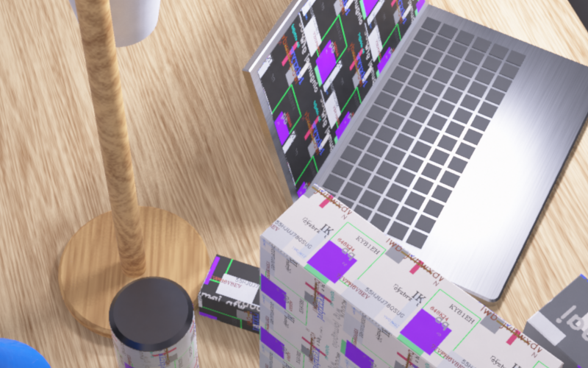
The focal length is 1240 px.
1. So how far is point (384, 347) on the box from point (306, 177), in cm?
39.5 centimeters
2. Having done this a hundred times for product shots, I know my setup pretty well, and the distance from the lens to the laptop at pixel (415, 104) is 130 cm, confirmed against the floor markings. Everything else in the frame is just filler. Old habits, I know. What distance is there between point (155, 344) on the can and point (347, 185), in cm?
31.2 centimeters
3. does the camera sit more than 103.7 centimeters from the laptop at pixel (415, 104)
yes
